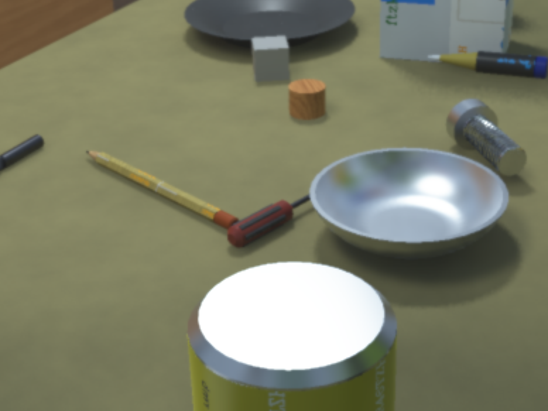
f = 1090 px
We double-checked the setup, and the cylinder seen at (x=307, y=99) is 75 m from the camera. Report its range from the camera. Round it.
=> About 75 centimeters, going by the photo. Is 75 m a typo?
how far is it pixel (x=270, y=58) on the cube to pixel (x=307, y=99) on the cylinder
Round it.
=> Straight line: 8 centimeters.
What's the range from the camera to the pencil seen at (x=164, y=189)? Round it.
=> The camera is 66 centimeters from the pencil seen at (x=164, y=189).
